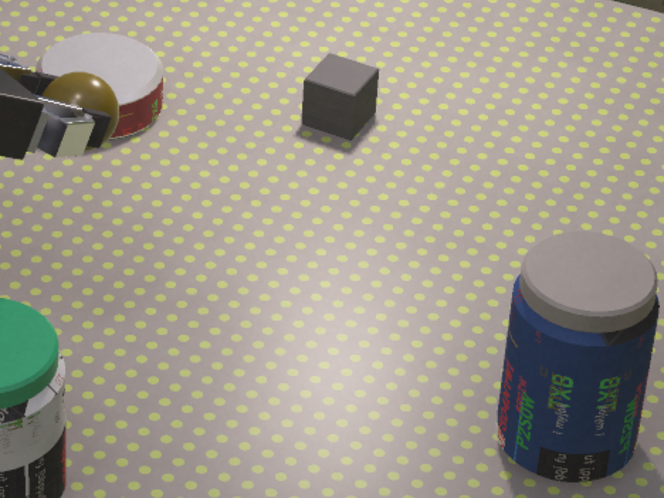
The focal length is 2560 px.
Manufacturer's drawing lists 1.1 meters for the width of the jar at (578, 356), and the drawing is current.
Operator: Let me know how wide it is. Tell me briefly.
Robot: It looks closer to 0.08 meters, so I'd double-check that 1.1 meters.
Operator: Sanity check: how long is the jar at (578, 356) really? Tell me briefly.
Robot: Maybe 0.14 meters.
